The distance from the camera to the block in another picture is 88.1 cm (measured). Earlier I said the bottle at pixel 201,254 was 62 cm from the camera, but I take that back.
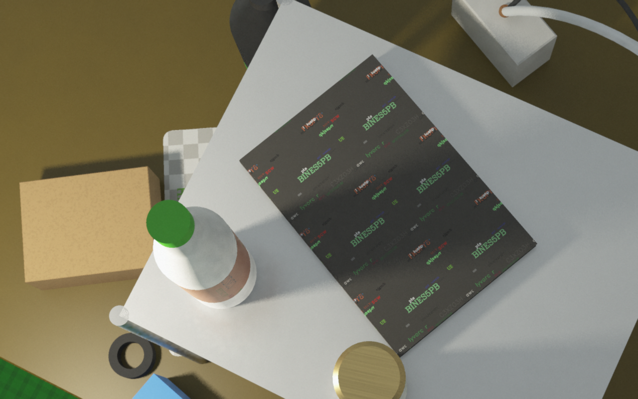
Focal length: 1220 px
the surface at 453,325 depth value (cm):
102
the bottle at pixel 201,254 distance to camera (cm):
87.3
